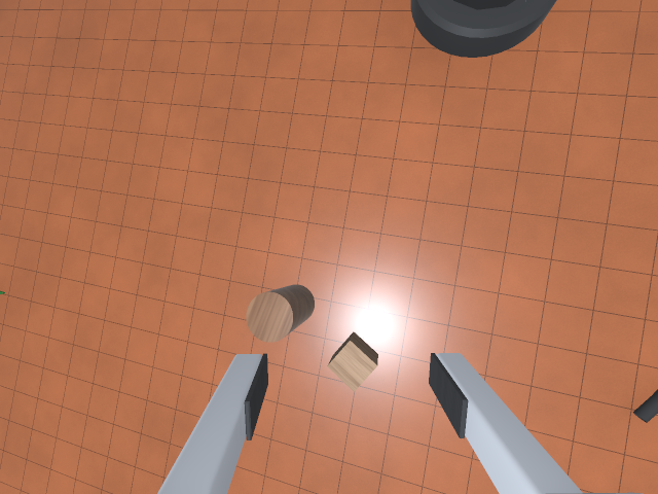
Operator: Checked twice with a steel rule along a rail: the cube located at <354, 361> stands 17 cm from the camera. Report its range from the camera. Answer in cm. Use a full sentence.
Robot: The camera sees the cube located at <354, 361> at a depth of 17 cm.
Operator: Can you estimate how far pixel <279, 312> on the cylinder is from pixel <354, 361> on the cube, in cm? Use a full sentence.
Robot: The 3D distance between pixel <354, 361> on the cube and pixel <279, 312> on the cylinder comes to 6 cm.
